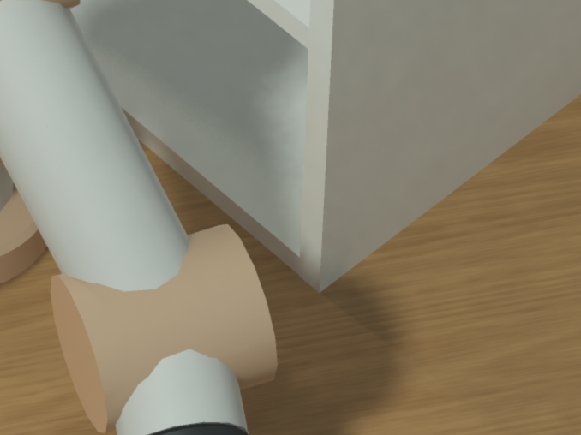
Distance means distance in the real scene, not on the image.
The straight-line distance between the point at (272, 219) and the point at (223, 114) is 0.09 meters.
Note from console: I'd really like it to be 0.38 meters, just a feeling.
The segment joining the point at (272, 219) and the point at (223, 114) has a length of 0.09 meters.
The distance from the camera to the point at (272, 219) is 2.04 meters.
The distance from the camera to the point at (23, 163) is 1.78 meters.
